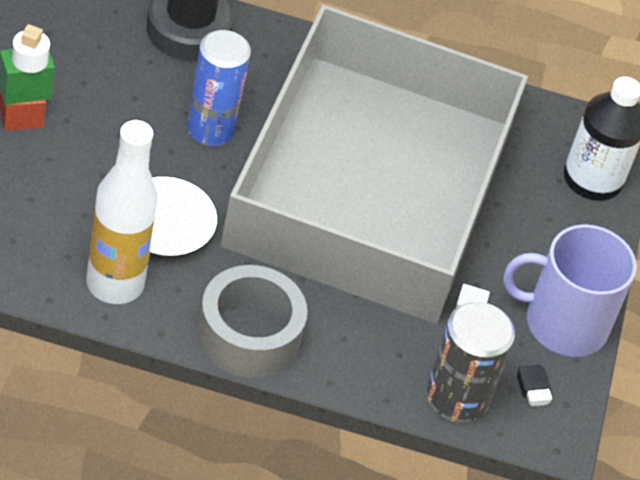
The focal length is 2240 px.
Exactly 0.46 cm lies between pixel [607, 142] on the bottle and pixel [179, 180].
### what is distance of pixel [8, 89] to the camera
2.35 metres

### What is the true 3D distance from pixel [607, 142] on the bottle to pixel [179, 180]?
I think there's been a mix-up: it looks like 0.46 metres, not 0.46 cm.

